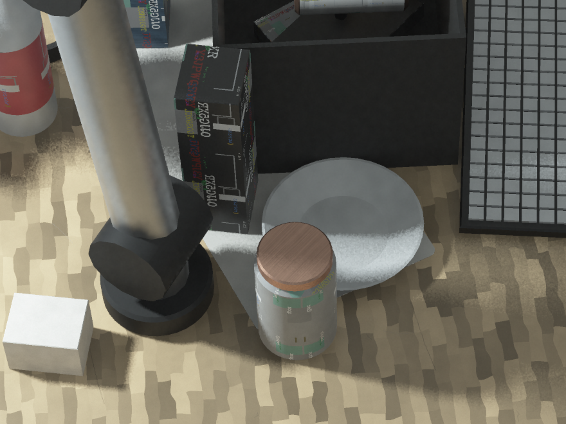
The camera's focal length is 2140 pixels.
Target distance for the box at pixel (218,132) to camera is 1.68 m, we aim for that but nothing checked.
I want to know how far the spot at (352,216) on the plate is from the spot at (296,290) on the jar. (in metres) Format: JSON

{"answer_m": 0.23}

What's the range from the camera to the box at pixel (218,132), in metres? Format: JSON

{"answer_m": 2.18}

